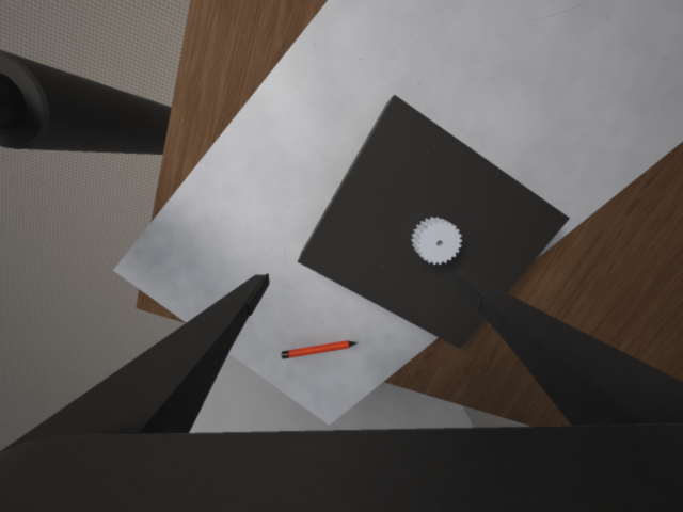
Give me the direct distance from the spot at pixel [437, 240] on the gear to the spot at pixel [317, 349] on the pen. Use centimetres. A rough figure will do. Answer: 22 centimeters
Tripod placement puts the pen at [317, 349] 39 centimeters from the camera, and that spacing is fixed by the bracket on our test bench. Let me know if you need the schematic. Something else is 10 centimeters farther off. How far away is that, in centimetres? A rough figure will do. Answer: 49 centimeters
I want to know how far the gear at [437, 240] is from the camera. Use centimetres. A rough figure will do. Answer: 29 centimeters
